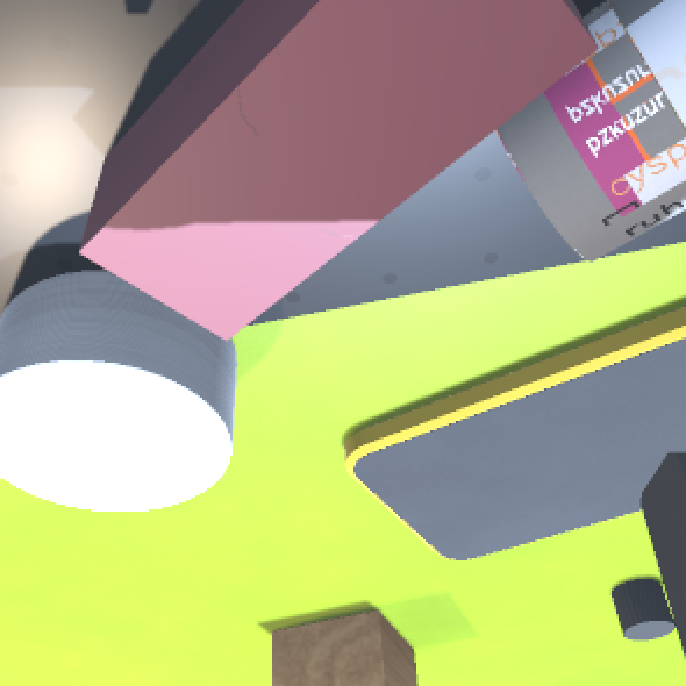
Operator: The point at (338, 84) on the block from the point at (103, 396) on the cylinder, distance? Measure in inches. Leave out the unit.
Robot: 3.1
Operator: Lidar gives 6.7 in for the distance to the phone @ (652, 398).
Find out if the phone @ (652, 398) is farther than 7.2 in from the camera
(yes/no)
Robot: No.
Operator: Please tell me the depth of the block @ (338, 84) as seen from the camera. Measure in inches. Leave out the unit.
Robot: 3.7
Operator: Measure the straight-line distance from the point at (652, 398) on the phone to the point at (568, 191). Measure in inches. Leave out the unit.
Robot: 3.4
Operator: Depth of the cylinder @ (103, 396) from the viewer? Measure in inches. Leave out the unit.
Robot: 5.3
